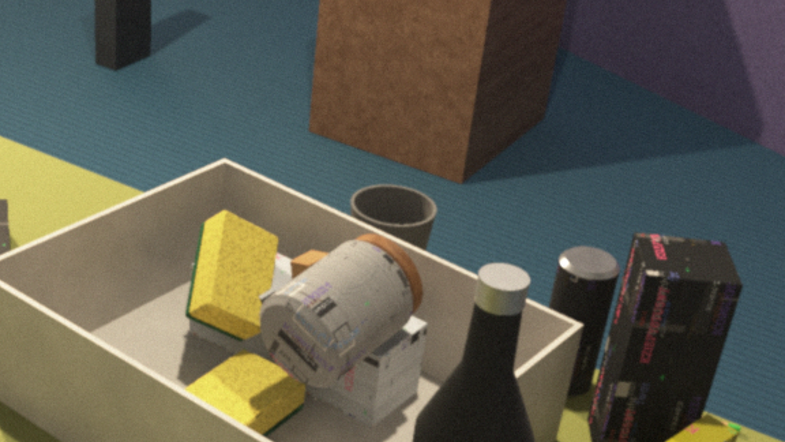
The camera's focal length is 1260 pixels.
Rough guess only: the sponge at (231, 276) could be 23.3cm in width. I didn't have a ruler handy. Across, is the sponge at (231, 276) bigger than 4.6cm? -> Yes
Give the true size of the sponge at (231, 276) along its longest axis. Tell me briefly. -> Roughly 10.2cm.
